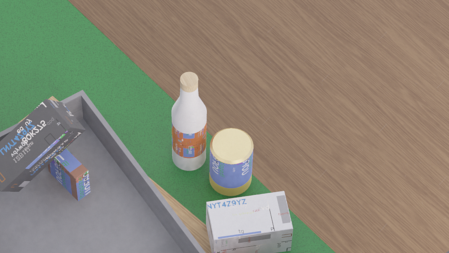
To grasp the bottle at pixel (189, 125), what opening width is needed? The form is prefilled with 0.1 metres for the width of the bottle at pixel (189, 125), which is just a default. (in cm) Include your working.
Depth ≈ 266.5 cm
Endpoints: (171, 121), (206, 121)
Size in pixels = 206 - 171 = 35 px
Focal length ≈ 1570 px
True size = depth · size in pixels / focal length = 266.5 · 35 / 1570 = 5.9 cm
